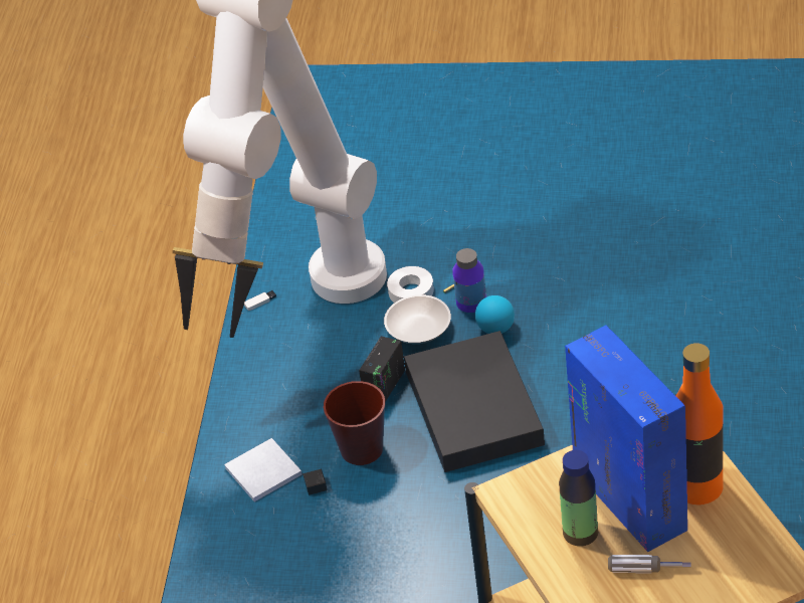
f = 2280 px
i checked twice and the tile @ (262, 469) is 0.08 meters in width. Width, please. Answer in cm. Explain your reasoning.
Physical size = 8.0 cm (given)
Answer: 8.0 cm
